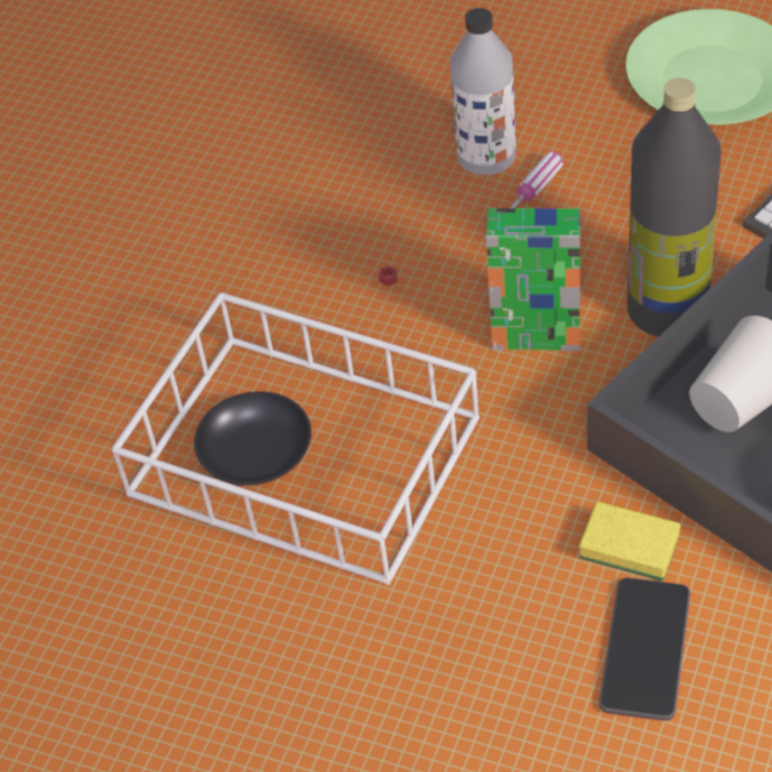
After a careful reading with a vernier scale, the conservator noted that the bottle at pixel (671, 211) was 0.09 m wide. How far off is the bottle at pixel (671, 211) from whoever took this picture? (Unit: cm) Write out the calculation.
Physical size = 9.0 cm (given)
Endpoints: (629, 206), (716, 208)
Apparent size = √((716 − 629)² + (208 − 206)²) = 87 px
Focal length ≈ 1800 px
Distance = focal length × physical size ÷ apparent size = 1800 × 9.0 ÷ 87 = 186.2 cm
